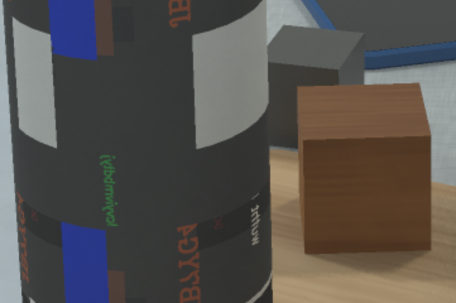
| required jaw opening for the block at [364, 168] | 4.5 centimeters |
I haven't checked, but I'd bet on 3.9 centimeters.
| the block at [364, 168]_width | 4.5 centimeters |
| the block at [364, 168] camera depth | 78.7 centimeters |
